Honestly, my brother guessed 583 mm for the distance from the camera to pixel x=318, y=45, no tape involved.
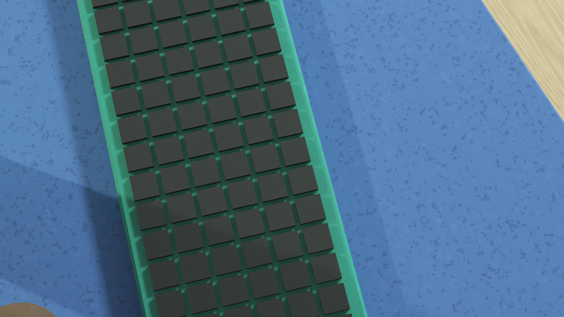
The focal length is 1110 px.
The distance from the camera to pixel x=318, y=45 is 727 mm.
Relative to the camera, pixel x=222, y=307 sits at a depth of 660 mm.
